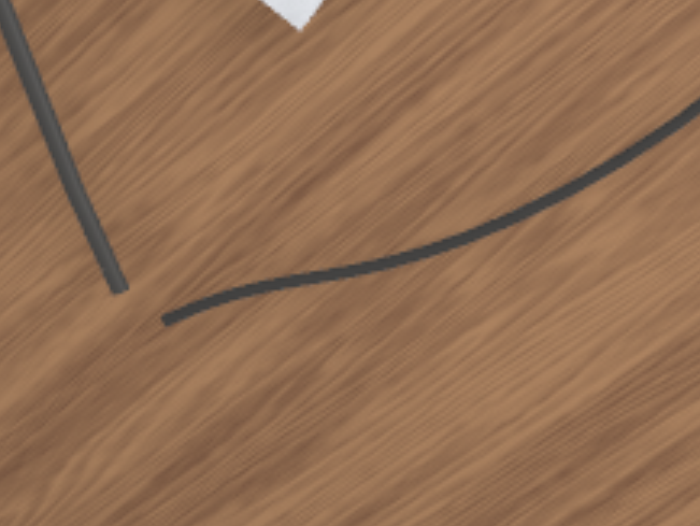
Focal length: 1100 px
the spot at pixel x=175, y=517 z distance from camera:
16.7 inches
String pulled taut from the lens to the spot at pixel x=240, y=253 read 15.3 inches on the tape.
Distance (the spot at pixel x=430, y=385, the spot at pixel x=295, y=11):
5.5 inches
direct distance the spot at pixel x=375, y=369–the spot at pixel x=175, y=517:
4 inches
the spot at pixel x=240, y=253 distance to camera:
15.3 inches
